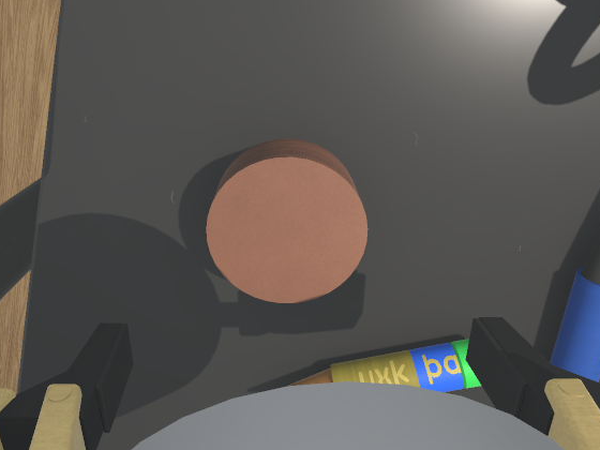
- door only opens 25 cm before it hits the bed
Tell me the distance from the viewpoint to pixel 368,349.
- 20 cm
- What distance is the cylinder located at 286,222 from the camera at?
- 15 cm
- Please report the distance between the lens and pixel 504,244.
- 19 cm
